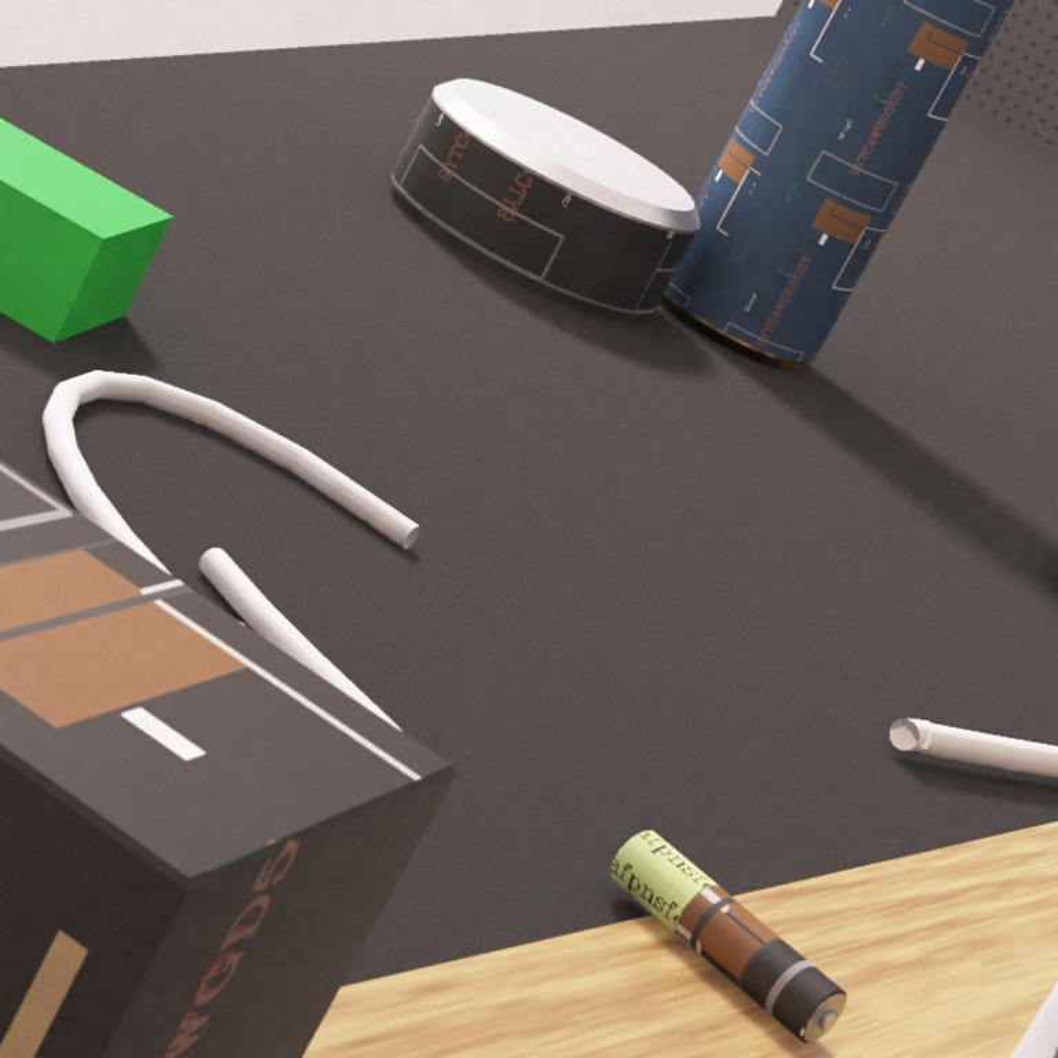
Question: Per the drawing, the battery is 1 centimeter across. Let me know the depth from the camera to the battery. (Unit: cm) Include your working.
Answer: True span = 1.0 cm (from the question)
Edges: (707, 960), (749, 911)
Span in pixels = sqrt((749 - 707)^2 + (960 - 911)^2) = 65 px
Focal length ≈ 3290 px
Distance = focal length * true span / span in pixels = 3290 * 1.0 / 65 = 50.6 cm
